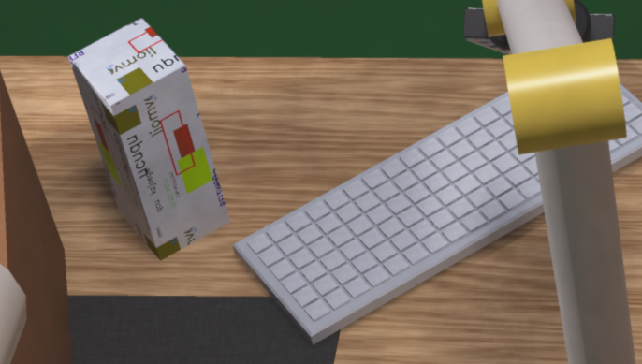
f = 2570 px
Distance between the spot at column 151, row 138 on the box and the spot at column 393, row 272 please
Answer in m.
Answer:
0.2 m
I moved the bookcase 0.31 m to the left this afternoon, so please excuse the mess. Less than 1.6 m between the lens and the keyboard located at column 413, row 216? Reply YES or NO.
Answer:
NO
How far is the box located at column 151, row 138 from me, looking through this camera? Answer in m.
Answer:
2.1 m
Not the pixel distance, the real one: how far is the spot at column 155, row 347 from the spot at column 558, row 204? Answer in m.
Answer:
0.8 m
